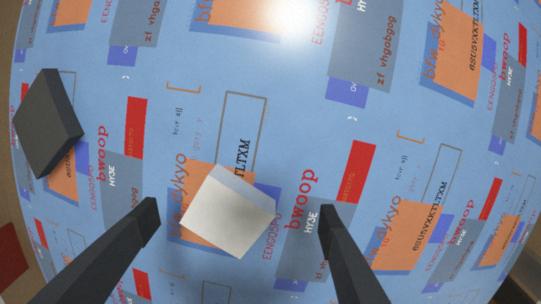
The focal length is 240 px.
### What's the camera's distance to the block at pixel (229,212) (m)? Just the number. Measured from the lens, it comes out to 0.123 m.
0.123

